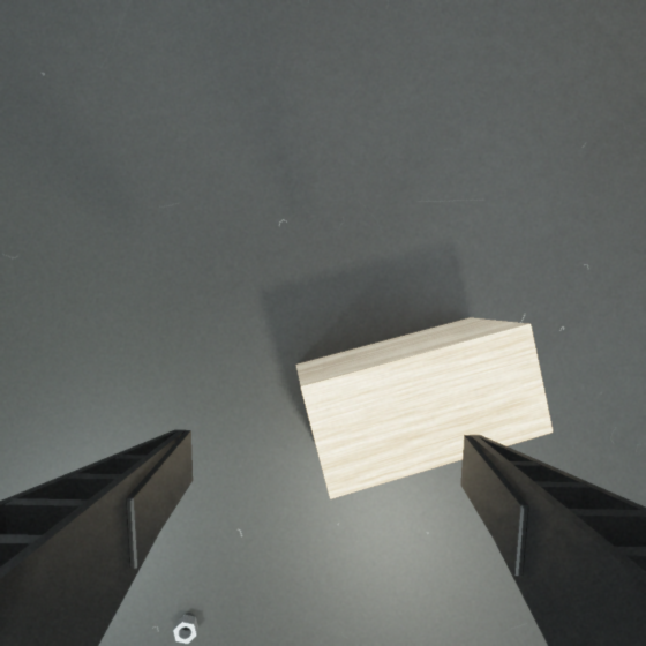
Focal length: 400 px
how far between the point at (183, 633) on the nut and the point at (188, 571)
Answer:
My estimate is 4 centimetres.
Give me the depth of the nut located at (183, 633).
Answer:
26 centimetres from the camera.
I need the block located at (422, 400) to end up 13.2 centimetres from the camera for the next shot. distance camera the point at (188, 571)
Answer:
The depth is 26 centimetres.
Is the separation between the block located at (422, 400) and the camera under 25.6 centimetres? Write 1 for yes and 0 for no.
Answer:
1
